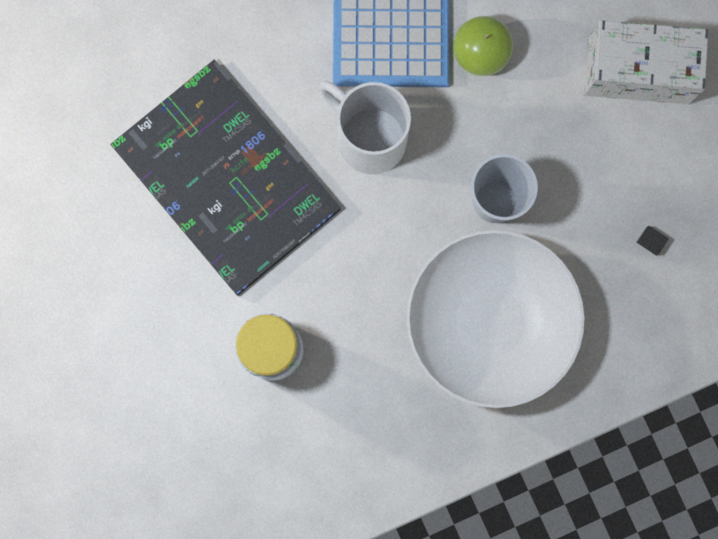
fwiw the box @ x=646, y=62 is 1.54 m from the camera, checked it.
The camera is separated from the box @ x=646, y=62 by 1.54 m.
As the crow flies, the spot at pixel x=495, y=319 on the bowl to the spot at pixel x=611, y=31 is 0.38 m.
